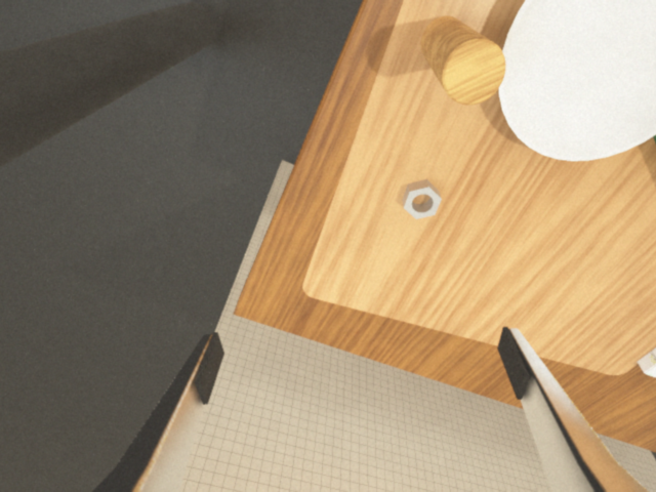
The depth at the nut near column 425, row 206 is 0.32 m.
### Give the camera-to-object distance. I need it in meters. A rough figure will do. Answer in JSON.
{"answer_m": 0.32}

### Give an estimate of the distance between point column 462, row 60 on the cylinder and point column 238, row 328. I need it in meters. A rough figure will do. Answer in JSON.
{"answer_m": 0.52}

